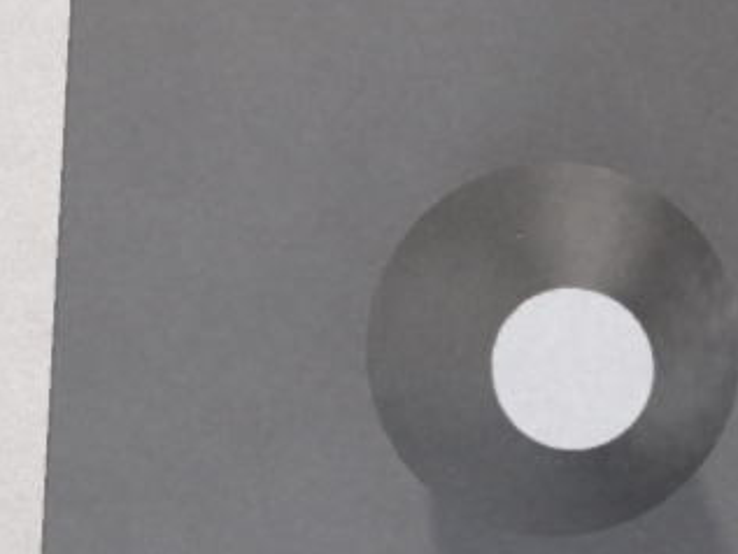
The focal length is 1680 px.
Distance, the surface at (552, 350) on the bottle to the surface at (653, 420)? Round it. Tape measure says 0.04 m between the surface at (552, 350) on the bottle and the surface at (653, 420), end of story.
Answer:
Taking depth into account, the surface at (552, 350) on the bottle and the surface at (653, 420) are 0.04 m apart.
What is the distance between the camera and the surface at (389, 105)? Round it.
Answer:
The range from the camera to the surface at (389, 105) is 0.52 m.
